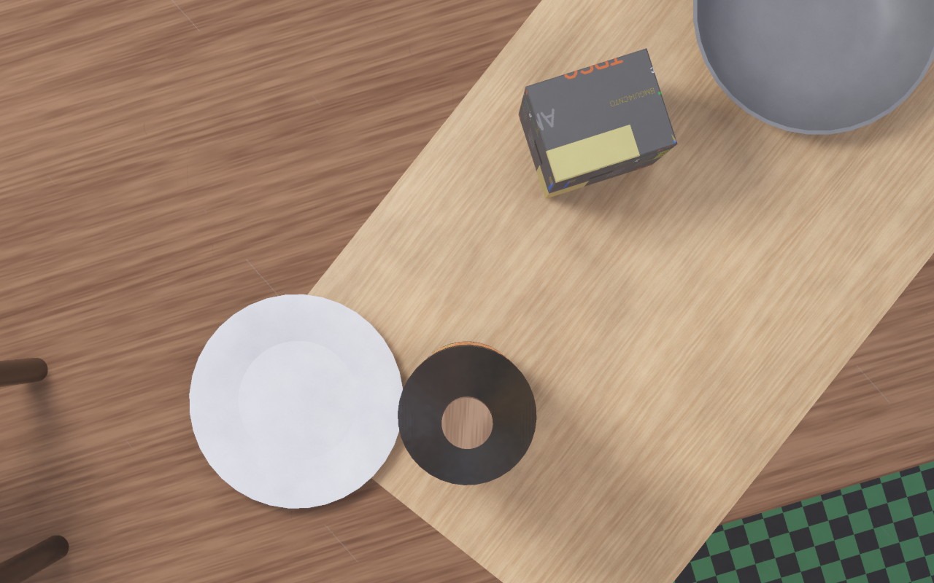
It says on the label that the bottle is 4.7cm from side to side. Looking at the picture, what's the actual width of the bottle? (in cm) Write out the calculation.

True span ≈ 4.7 cm (from the question)
Answer: 4.7 cm
